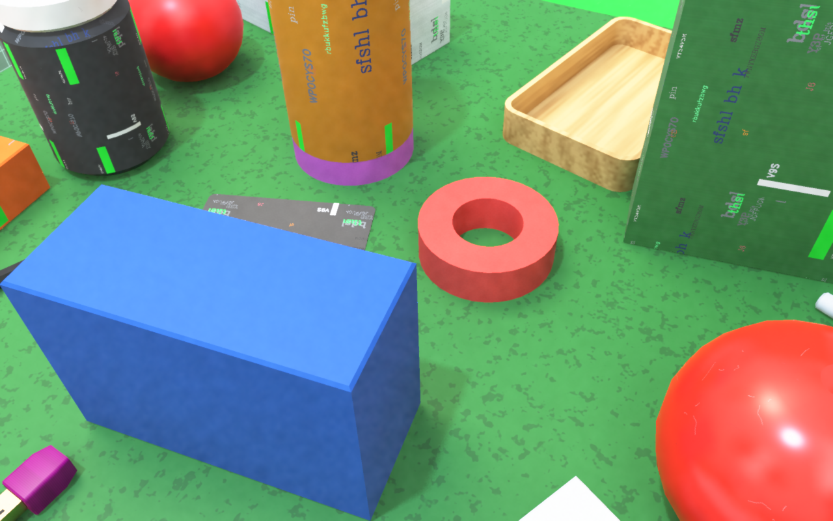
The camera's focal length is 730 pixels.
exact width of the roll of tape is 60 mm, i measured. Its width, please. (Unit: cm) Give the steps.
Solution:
Physical span = 6.0 cm, as given
No estimate is needed, so the answer is 6.0 cm.
